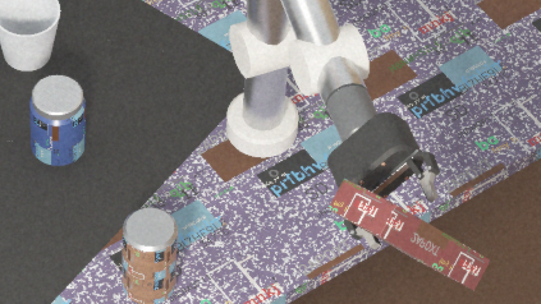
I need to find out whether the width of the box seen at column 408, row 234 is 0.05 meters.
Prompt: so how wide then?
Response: 0.04 meters

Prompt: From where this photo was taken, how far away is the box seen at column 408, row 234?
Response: 3.18 meters

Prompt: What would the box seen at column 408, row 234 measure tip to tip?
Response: 0.2 meters

